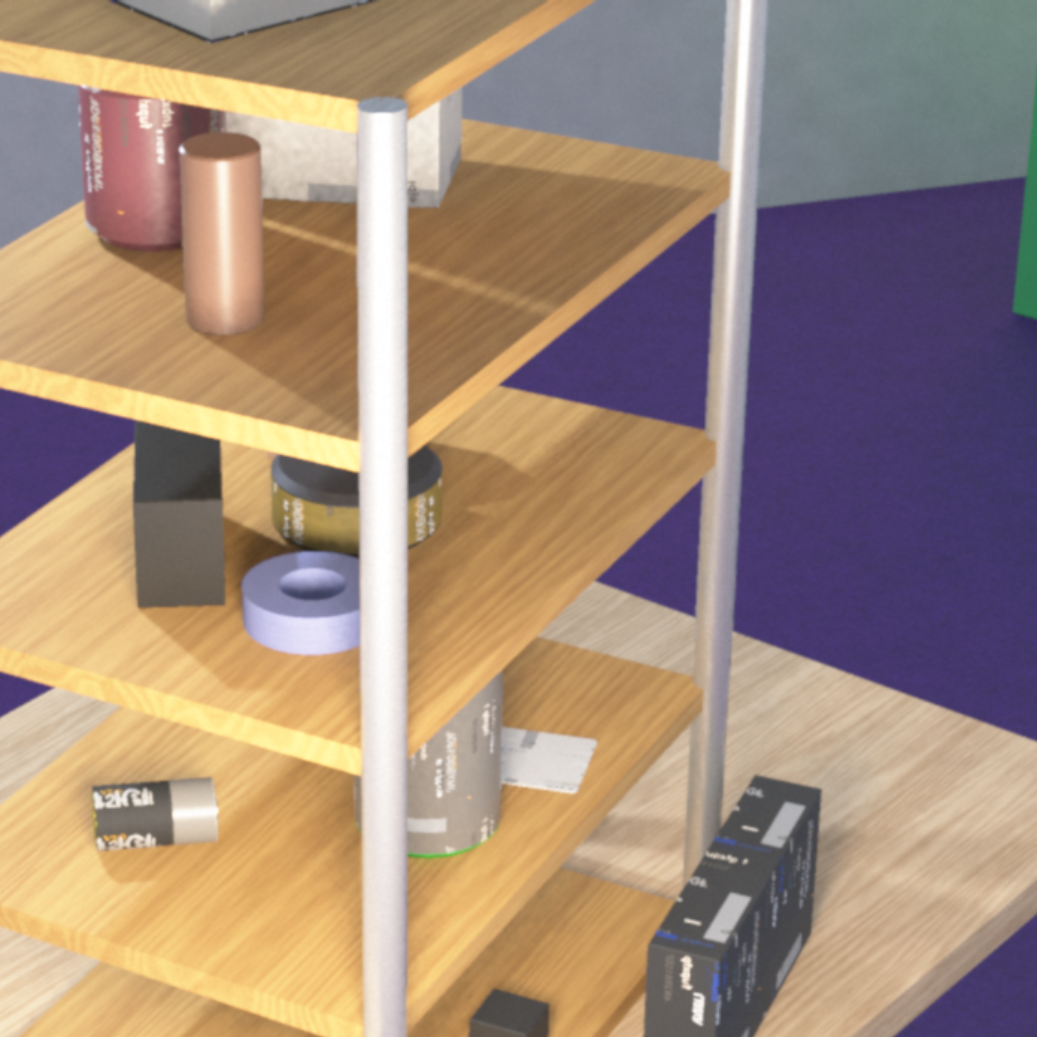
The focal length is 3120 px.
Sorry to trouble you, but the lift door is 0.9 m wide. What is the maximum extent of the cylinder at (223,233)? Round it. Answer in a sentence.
I make the cylinder at (223,233) about 0.1 m.

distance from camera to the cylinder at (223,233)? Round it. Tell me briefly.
Depth: 1.4 m.

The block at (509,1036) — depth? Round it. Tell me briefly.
About 1.6 m.

